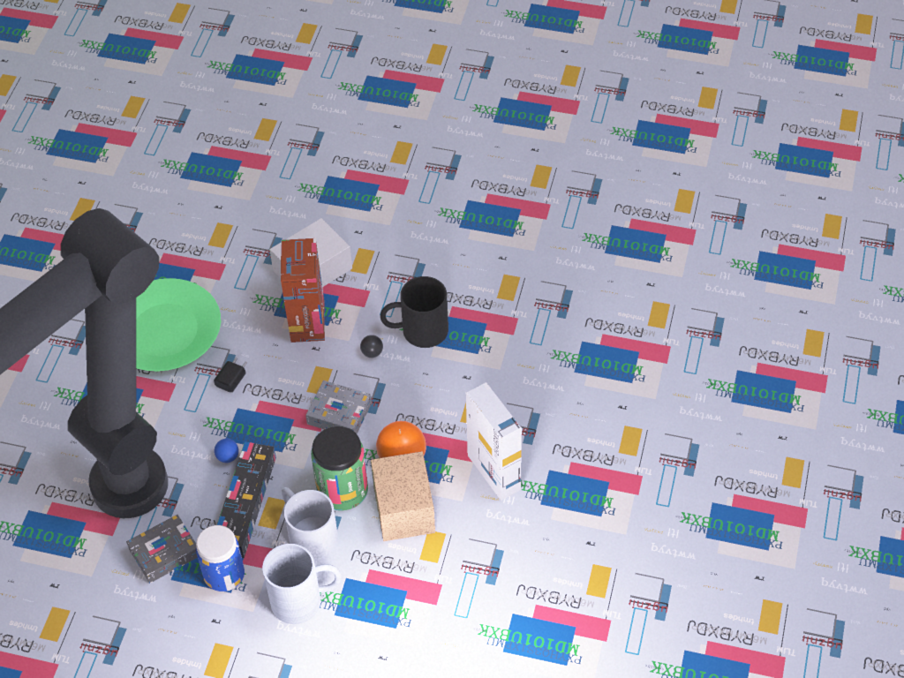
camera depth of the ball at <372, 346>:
2.91 meters
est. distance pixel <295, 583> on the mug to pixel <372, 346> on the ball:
0.44 meters
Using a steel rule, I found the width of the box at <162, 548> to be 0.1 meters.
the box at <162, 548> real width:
0.1 meters
